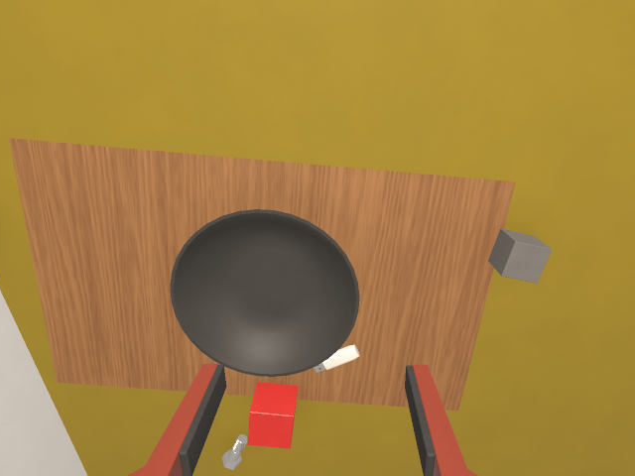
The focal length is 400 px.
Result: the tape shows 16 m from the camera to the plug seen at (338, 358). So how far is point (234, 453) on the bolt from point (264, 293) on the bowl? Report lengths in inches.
Close to 7.9 in.
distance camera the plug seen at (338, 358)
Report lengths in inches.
16 m can't be right. It looks like about 16 in.
